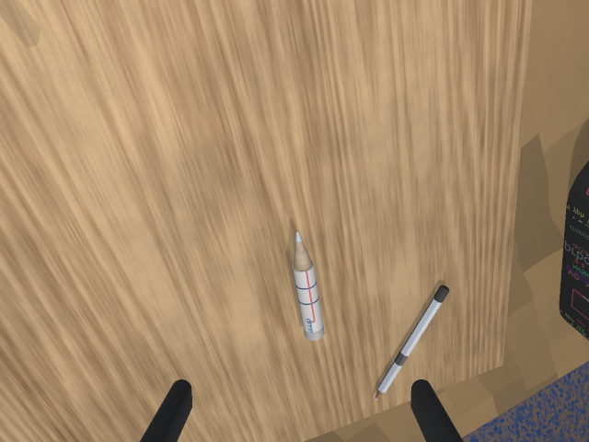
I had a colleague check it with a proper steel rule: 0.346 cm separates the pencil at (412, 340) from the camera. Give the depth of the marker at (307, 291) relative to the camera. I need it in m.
0.284m
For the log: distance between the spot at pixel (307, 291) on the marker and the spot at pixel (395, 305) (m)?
0.085m
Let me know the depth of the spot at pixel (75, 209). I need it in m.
0.236m
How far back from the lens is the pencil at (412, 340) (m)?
It looks closer to 0.346m, so I'd double-check that 0.346 cm.
